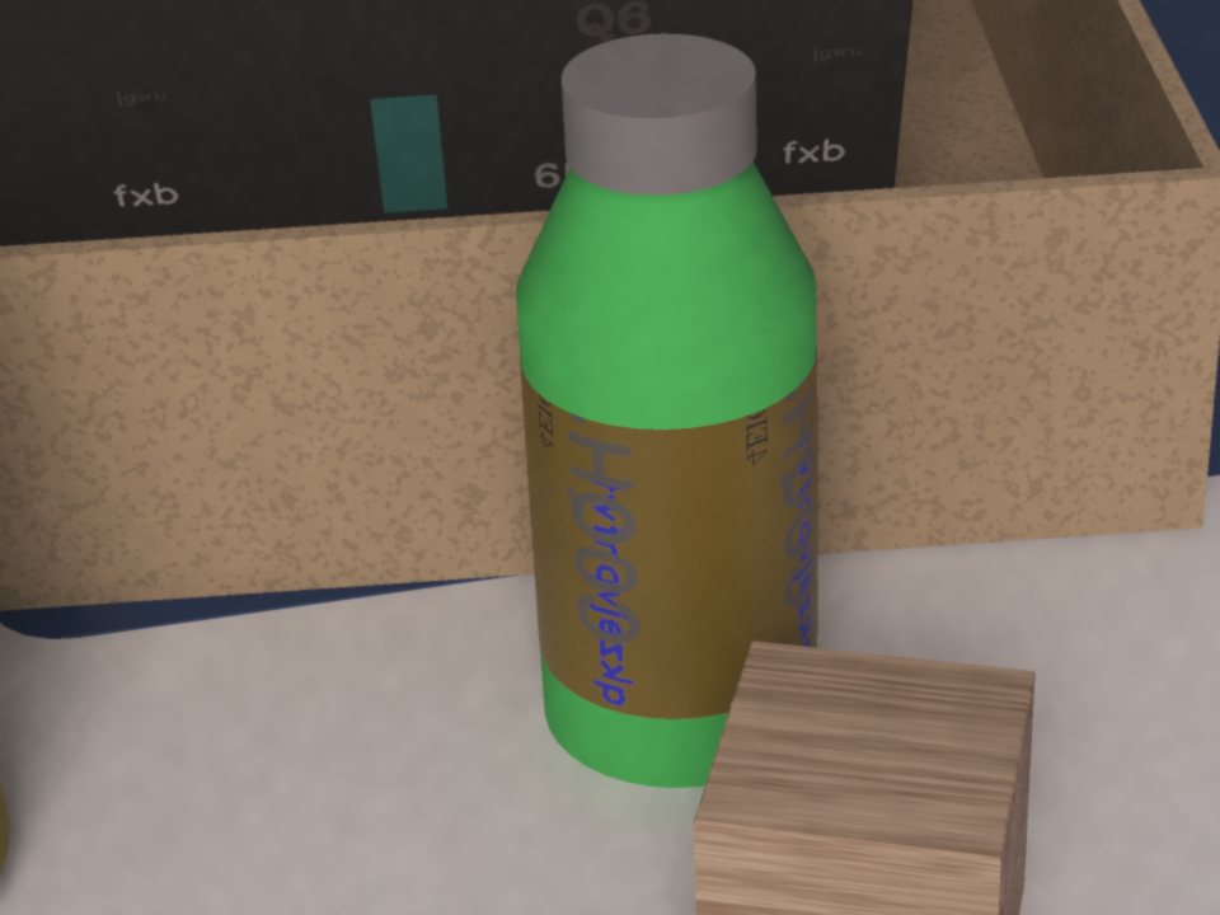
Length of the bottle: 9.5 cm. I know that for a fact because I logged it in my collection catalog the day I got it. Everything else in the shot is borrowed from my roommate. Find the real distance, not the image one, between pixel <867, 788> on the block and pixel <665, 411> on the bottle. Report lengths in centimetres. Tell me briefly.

It comes to 5.1 cm.

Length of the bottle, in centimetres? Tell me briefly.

It's 9.5 cm long.

